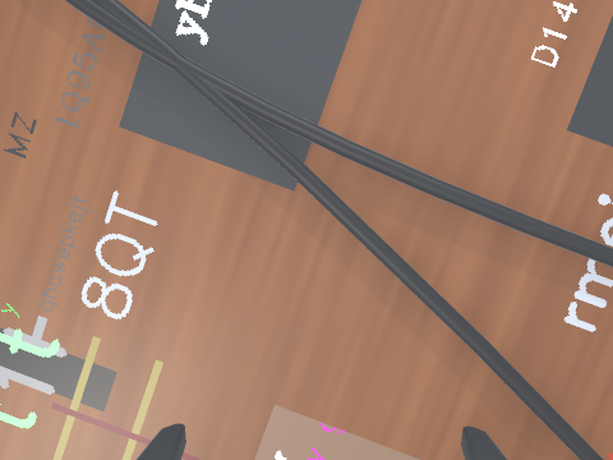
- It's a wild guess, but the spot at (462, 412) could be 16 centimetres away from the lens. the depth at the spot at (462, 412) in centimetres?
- The z-distance from the camera to the spot at (462, 412) is 11.4 centimetres.
